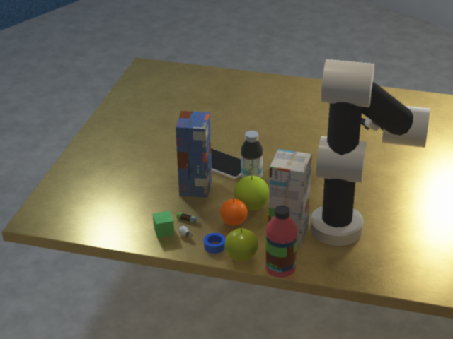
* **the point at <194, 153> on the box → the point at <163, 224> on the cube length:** 18 cm
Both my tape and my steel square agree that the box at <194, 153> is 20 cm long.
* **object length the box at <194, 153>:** 20 cm
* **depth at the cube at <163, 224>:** 191 cm
